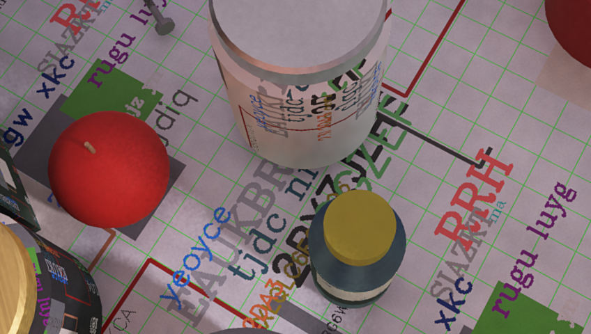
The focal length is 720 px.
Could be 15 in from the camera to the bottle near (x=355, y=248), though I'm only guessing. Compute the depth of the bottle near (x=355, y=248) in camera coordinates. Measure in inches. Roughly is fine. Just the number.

12

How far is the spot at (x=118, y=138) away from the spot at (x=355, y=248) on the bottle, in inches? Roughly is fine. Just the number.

5

